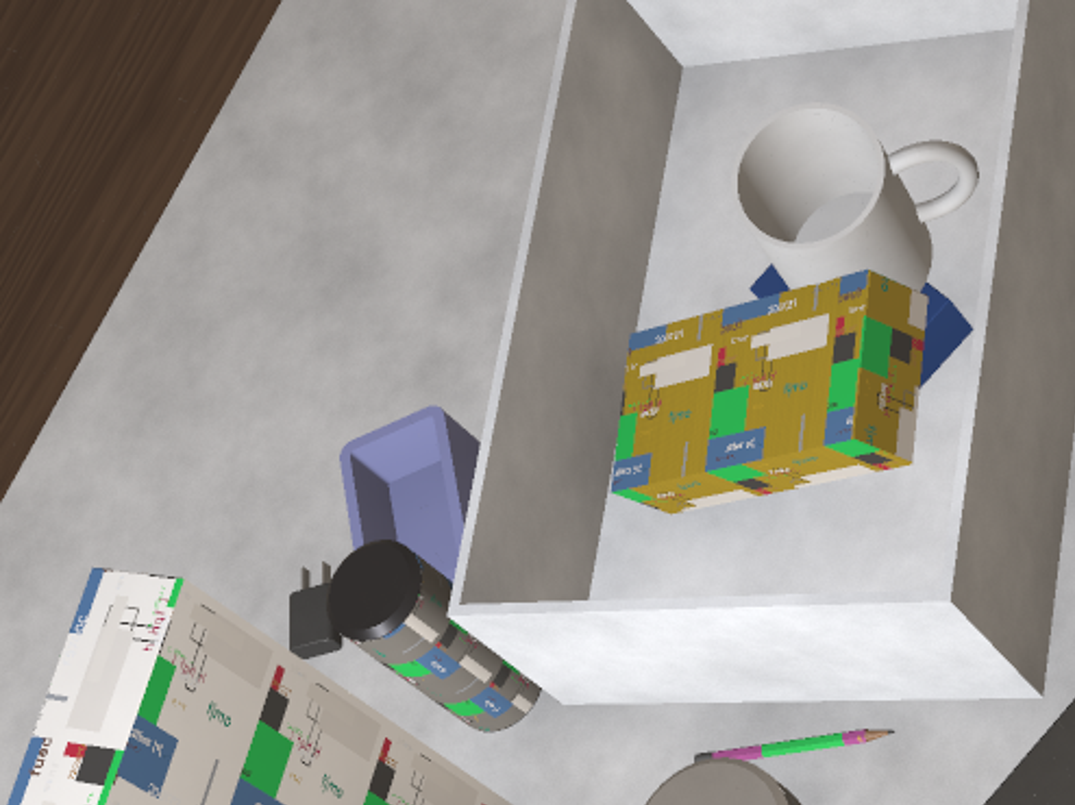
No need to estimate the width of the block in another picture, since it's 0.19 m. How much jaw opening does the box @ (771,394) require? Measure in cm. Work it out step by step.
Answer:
Depth: about 155.6 cm
Opposite edges: (750, 300), (789, 488)
Span in the image = sqrt((789 - 750)^2 + (488 - 300)^2) = 192 px
Focal length: about 3170 px
Actual span = depth * span in the image / focal length = 155.6 * 192 / 3170 = 9.4 cm
